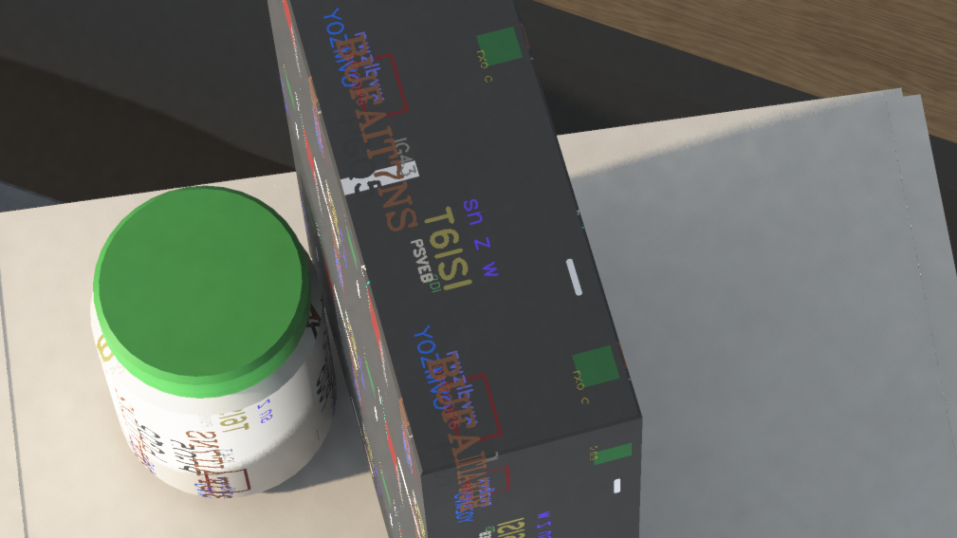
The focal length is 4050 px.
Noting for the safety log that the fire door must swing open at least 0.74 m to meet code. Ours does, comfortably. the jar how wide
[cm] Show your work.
Depth ≈ 123.0 cm
Edges: (103, 369), (324, 314)
Span in the image = √((324 - 103)² + (369 - 314)²) = 228 px
Physical span = depth × span in the image / focal length = 123.0 × 228 / 4050 = 6.9 cm
